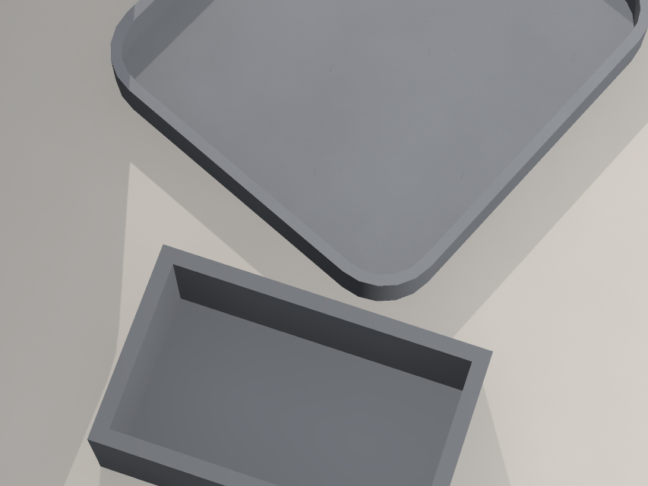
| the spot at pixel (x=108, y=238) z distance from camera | 82.8 centimeters |
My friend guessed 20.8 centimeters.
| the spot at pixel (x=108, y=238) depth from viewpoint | 82.8 centimeters |
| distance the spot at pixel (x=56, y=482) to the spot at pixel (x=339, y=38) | 23.4 centimeters |
